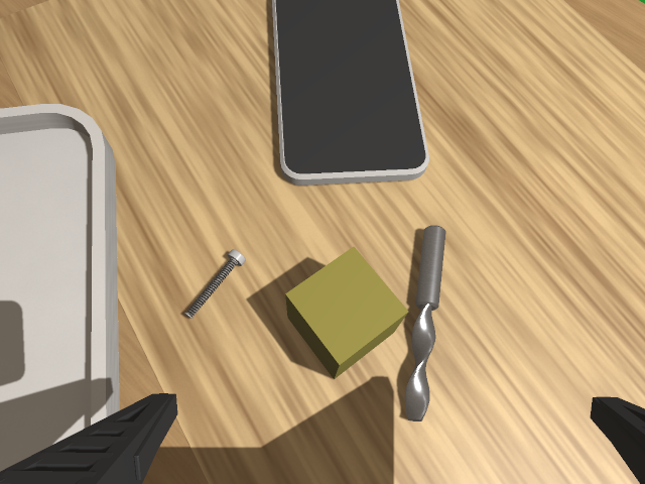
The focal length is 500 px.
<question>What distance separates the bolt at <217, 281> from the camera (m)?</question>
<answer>approx. 0.205 meters</answer>
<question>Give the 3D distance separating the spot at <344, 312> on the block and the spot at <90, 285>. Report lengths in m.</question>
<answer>approx. 0.107 meters</answer>
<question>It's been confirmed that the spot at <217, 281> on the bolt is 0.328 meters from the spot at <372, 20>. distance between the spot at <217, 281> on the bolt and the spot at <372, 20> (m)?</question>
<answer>0.328 meters</answer>
